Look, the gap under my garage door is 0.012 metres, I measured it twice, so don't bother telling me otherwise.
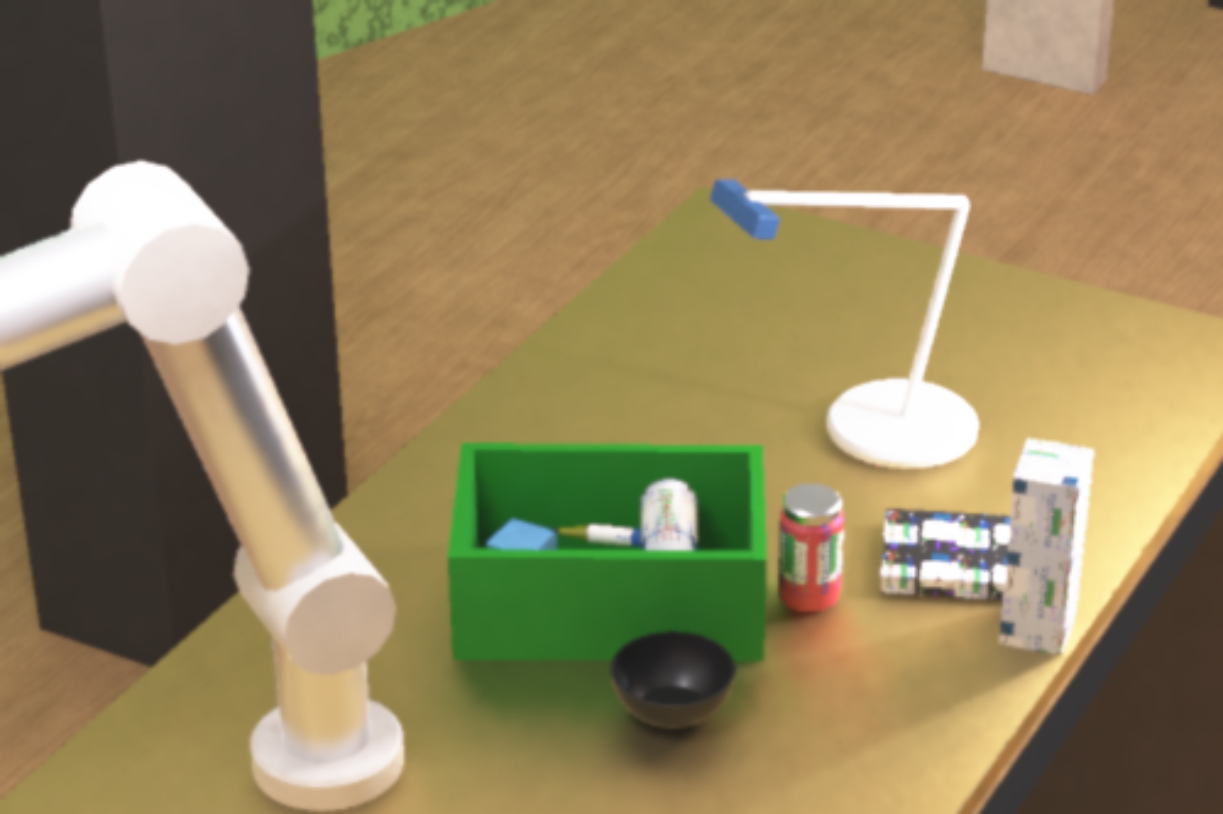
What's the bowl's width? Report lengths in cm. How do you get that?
Distance from the camera ≈ 272.8 cm
Edge pixels: (612, 679), (732, 679)
Size in pixels = 732 − 612 = 120 px
Focal length ≈ 2900 px
Actual size = distance from the camera × size in pixels ÷ focal length = 272.8 × 120 ÷ 2900 = 11.3 cm
